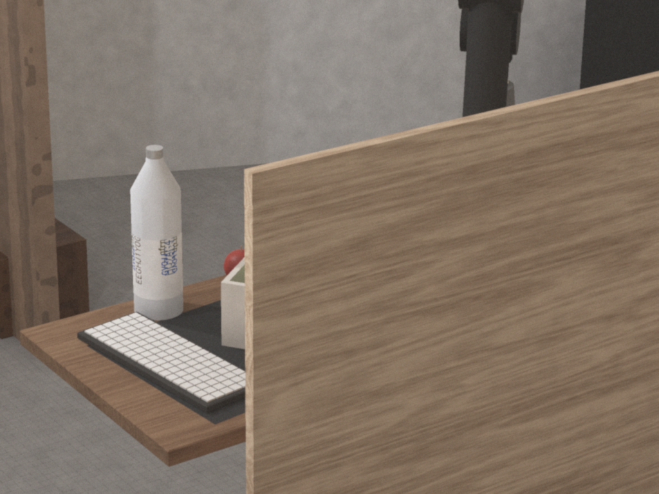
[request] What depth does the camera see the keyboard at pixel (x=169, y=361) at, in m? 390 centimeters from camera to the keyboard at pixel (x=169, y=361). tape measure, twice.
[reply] 3.9 m
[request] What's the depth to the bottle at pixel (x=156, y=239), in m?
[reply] ~4.05 m
